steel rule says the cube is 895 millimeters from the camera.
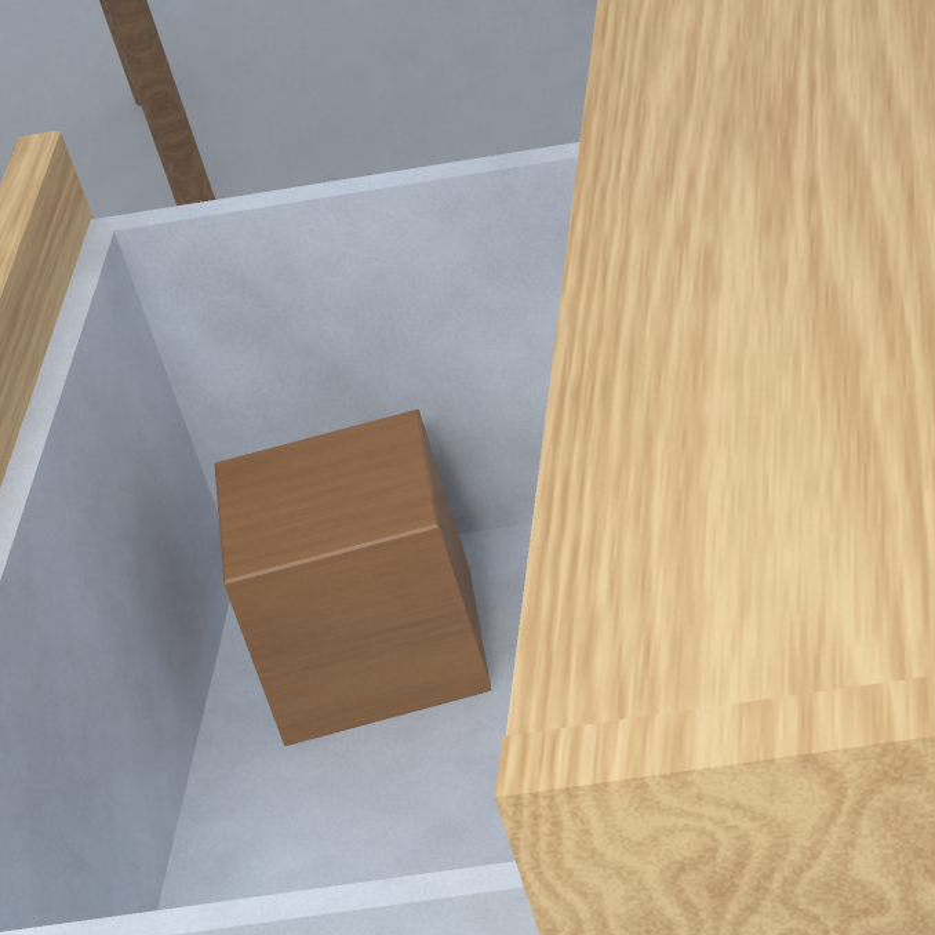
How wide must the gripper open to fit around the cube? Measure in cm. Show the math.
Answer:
Depth = 89.5 cm (as stated)
Opposite edges: (233, 609), (462, 547)
Size in the image = √((462 - 233)² + (609 - 547)²) = 237 px
Focal length ≈ 3390 px
True size = depth · size in the image / focal length = 89.5 · 237 / 3390 = 6.3 cm
